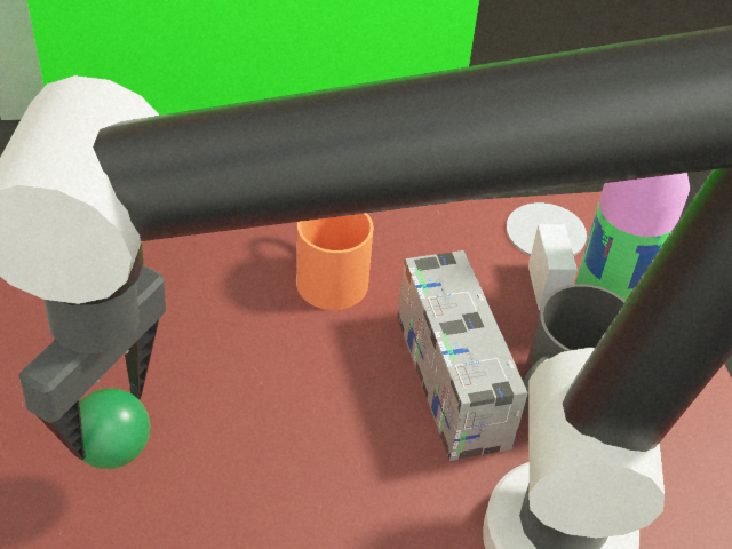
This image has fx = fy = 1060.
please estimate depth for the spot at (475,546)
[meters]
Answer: 0.92
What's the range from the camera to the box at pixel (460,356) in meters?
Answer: 0.953
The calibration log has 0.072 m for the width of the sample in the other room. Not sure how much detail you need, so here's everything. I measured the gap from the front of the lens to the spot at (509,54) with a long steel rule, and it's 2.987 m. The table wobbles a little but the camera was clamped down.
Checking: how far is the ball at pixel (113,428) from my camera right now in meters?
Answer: 0.847
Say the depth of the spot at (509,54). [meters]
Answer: 2.987
